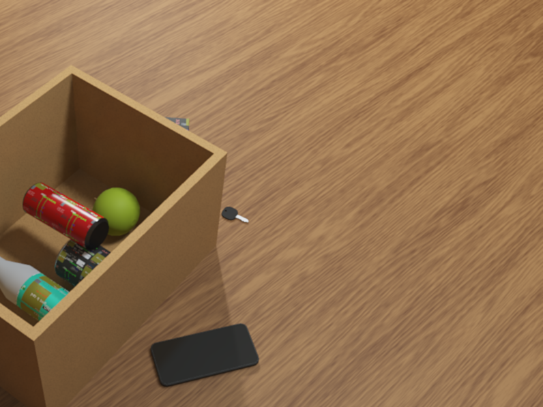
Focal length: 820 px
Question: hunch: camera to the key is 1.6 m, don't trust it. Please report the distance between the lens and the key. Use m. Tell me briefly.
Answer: Roughly 1.4 m.

